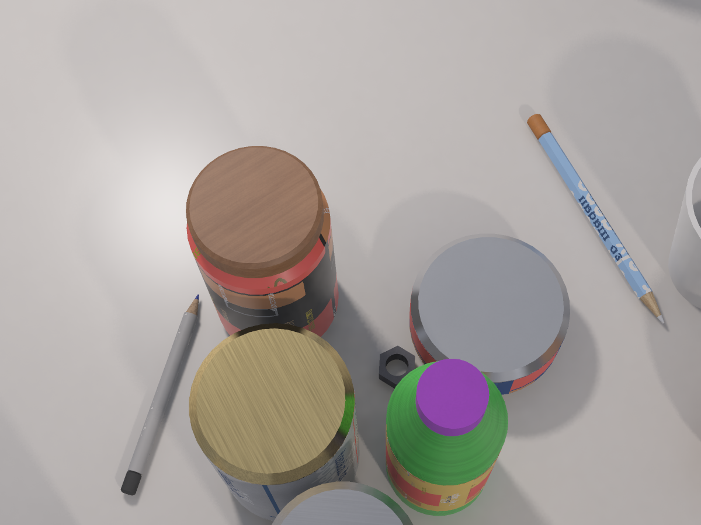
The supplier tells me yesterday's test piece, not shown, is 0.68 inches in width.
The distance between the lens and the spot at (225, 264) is 19 inches.
